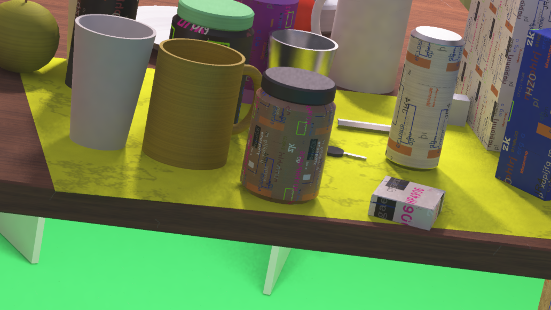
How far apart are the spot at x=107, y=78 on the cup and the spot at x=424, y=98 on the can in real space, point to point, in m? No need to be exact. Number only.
0.3
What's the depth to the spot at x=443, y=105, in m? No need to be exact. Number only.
1.9
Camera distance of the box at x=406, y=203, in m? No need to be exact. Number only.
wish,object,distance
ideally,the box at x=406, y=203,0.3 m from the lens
1.8
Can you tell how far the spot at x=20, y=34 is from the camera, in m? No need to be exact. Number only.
2
